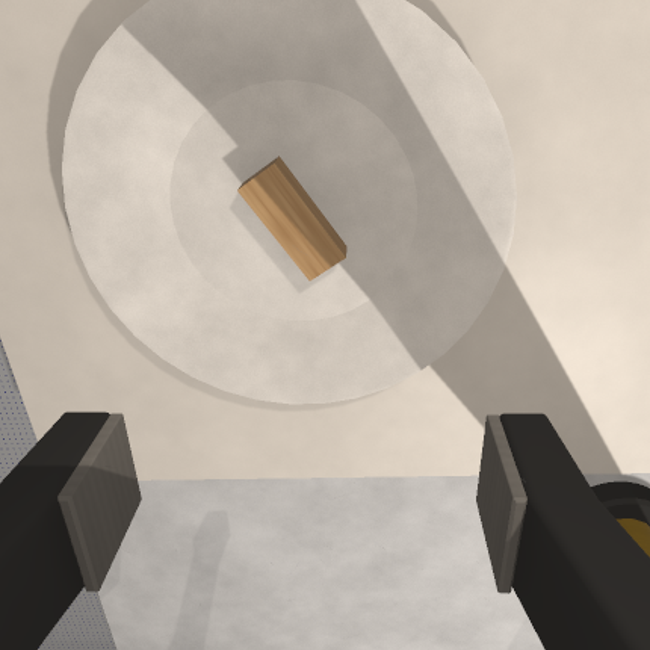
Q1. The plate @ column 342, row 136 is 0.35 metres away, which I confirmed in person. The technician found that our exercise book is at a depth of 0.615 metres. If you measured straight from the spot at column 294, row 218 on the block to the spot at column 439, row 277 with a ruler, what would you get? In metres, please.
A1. 0.106

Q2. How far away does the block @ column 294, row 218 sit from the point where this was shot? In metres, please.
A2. 0.356

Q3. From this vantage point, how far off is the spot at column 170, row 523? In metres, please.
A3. 0.529

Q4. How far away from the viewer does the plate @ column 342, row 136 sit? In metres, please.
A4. 0.35

